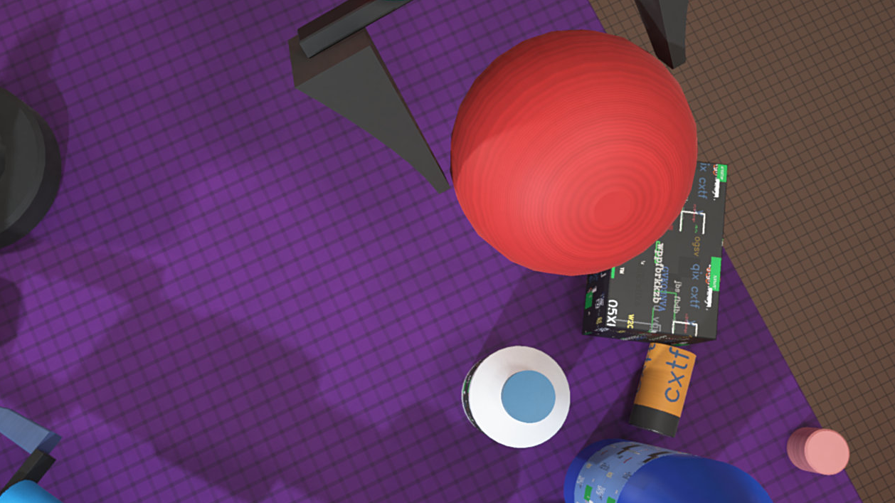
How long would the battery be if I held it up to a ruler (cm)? The overall length of the battery works out to 6.2 cm.
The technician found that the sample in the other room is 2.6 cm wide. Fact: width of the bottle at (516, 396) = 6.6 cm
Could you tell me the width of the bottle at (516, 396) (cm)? The physical width of the bottle at (516, 396) comes out to 6.6 cm.
